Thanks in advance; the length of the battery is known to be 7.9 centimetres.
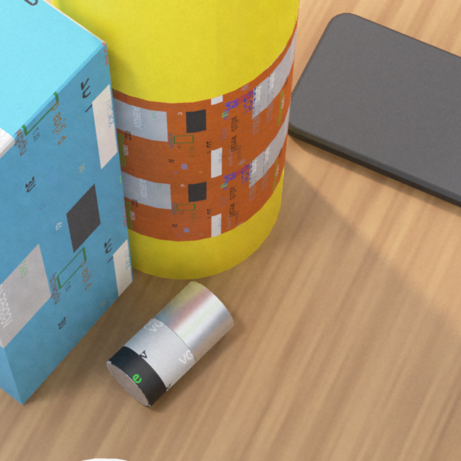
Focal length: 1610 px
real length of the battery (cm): 7.9
